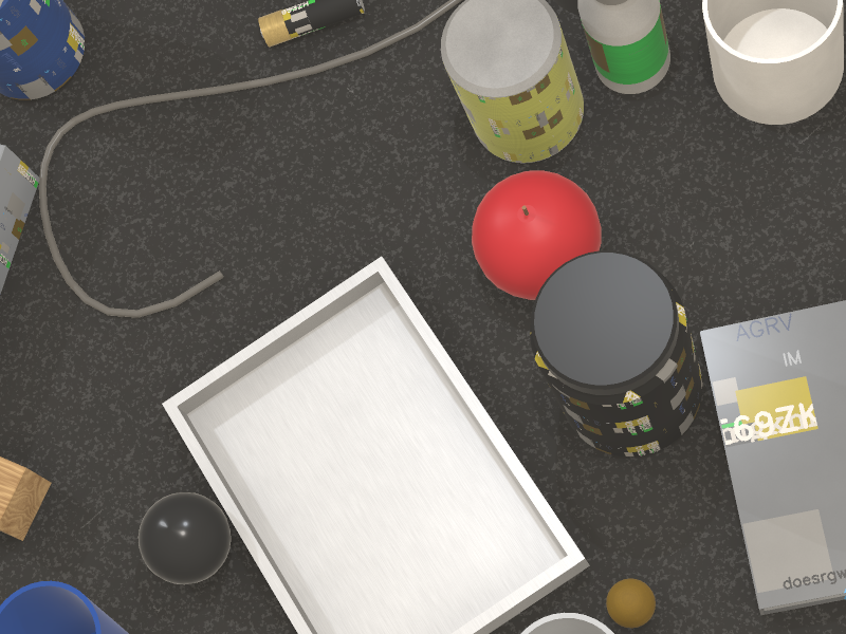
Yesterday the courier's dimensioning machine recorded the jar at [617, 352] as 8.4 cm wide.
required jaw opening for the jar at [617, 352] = 8.4 cm
